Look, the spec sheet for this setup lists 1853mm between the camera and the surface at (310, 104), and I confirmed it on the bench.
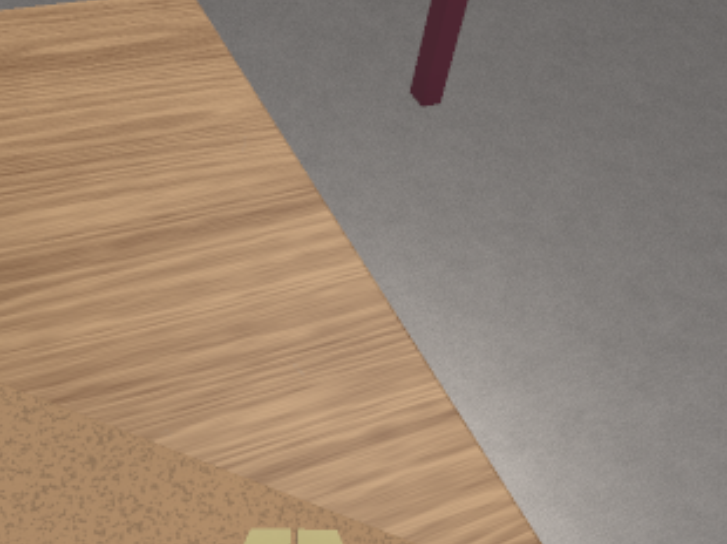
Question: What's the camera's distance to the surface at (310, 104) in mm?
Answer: 1853mm

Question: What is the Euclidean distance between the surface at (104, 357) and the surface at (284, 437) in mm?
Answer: 56mm

